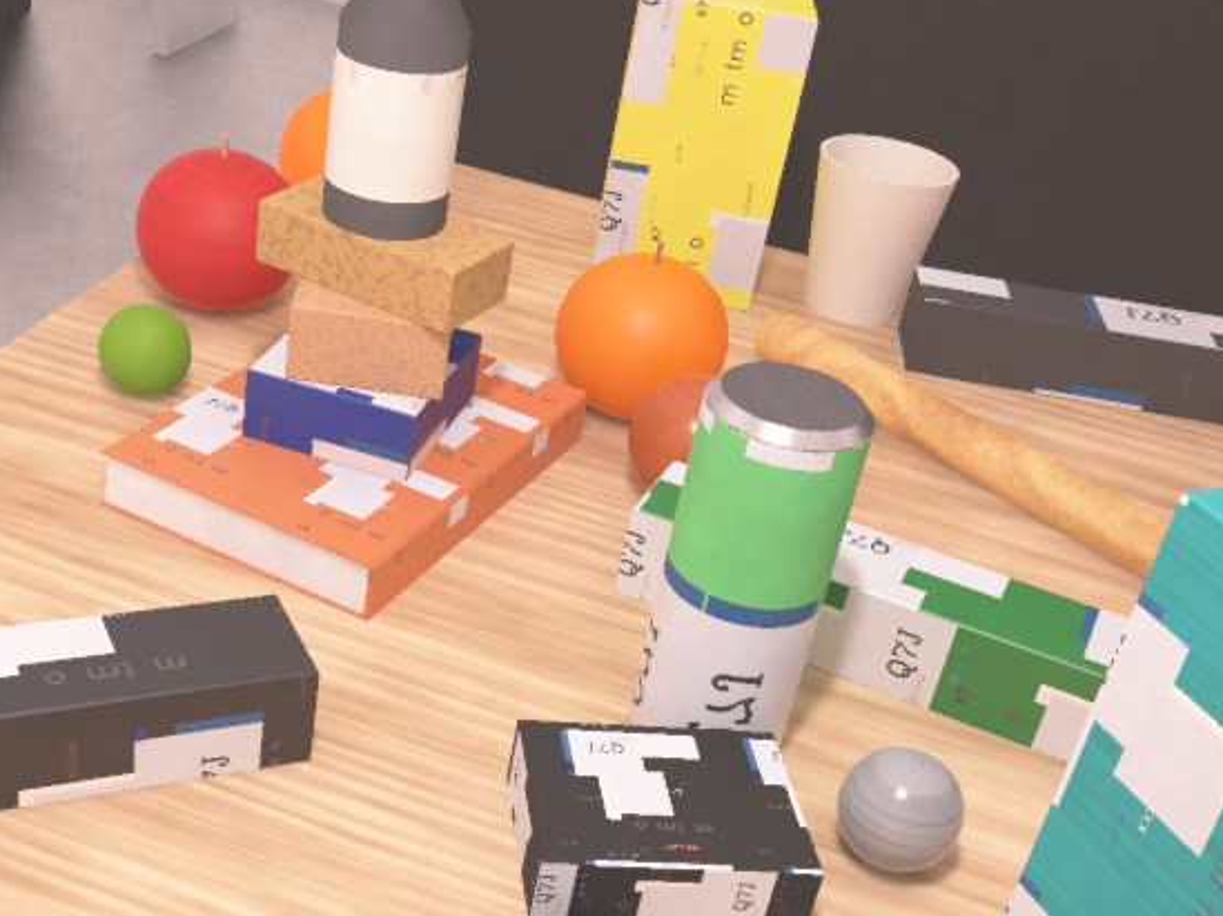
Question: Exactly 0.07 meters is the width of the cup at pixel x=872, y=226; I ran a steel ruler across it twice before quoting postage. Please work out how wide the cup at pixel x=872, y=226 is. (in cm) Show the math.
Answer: Actual size ≈ 7.0 cm (given)
There's nothing to calculate: the width is 7.0 cm.
